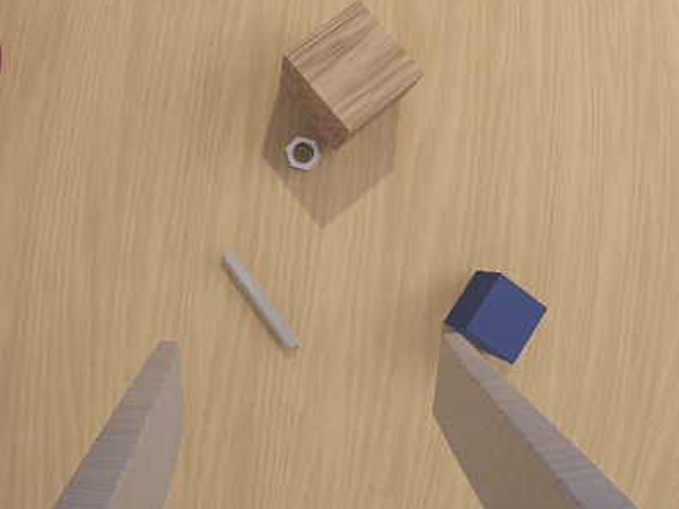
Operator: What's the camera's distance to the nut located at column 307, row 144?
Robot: Maybe 0.231 m.
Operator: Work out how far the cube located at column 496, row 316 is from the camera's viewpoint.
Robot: Roughly 0.22 m.
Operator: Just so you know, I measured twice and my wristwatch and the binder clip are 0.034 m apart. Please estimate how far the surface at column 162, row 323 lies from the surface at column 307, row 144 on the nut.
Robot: I'd say 0.097 m.
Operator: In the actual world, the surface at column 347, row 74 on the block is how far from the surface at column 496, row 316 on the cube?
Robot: approx 0.111 m
